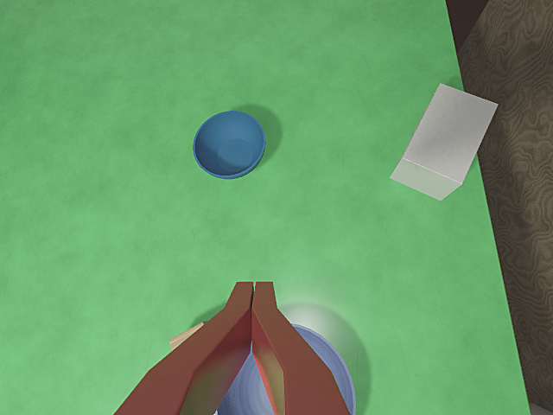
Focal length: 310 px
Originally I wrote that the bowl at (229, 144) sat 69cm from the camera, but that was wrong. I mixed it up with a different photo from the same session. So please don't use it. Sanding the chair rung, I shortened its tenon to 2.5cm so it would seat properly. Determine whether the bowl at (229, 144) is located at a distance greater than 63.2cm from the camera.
No
